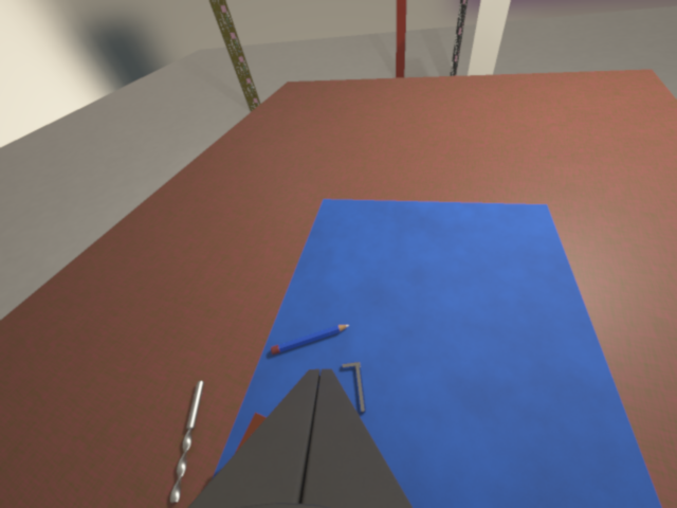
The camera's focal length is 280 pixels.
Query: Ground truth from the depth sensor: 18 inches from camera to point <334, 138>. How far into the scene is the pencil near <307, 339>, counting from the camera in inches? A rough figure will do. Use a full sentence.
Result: The pencil near <307, 339> is at a depth of 9 inches.
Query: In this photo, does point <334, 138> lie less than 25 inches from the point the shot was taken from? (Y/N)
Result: Y
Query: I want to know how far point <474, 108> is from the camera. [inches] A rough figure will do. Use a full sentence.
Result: The camera is separated from point <474, 108> by 18 inches.
